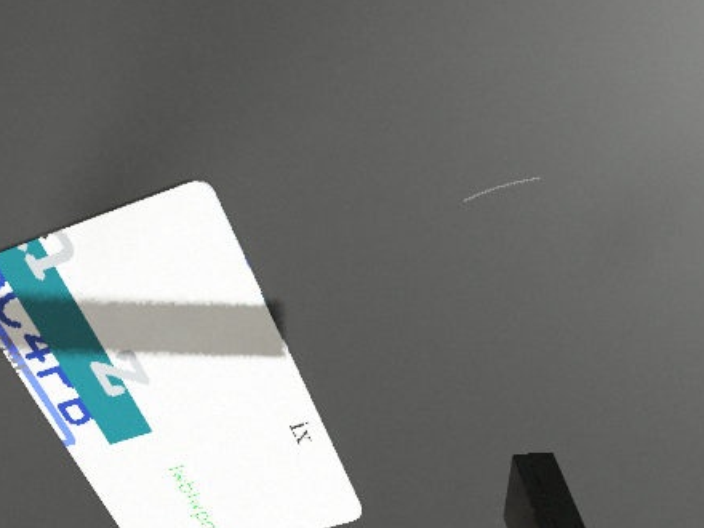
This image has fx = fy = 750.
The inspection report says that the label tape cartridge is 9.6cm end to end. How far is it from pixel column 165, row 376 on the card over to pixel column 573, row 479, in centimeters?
approximately 9cm
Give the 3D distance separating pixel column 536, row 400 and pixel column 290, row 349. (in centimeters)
approximately 5.1cm
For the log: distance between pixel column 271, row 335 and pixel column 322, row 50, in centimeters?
approximately 5.5cm
